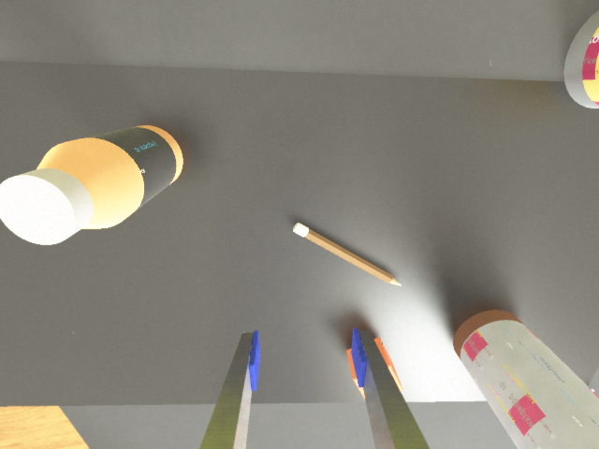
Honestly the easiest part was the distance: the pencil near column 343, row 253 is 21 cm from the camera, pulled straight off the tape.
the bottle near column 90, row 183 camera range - 11 cm
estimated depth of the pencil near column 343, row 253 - 21 cm
